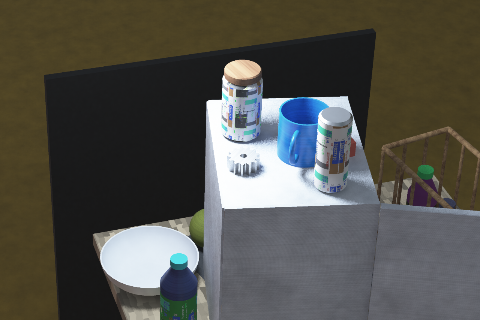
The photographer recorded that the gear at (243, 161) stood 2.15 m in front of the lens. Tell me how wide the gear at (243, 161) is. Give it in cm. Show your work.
Depth ≈ 215.0 cm (from the question)
Endpoints: (227, 160), (259, 162)
Apparent size = √((259 - 227)² + (162 - 160)²) = 32 px
Focal length ≈ 1350 px
Real size = depth · apparent size / focal length = 215.0 · 32 / 1350 = 5.1 cm
